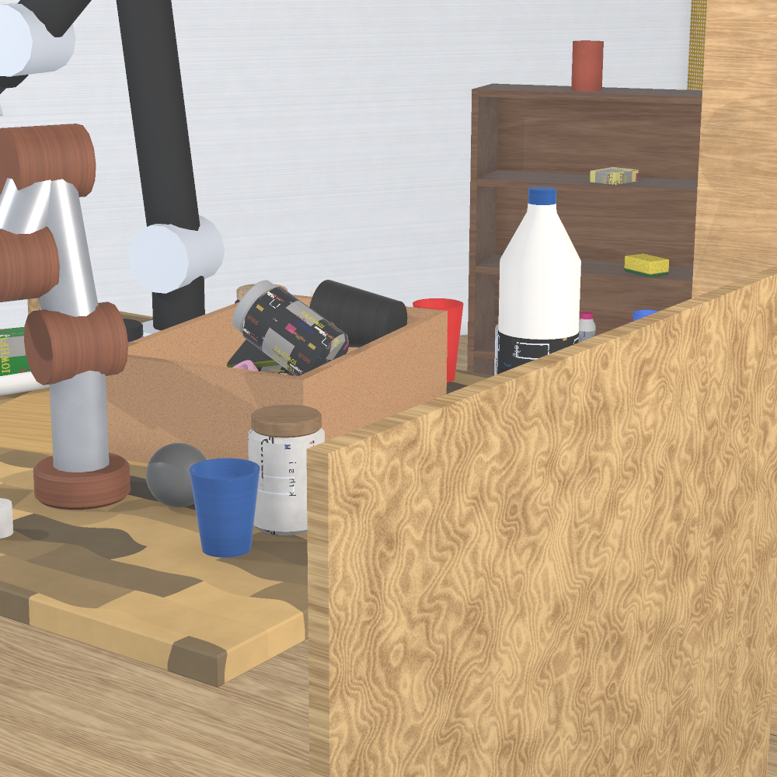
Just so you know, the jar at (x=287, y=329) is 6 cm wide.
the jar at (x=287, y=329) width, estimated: 6 cm
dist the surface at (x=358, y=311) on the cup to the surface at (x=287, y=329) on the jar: 16 cm
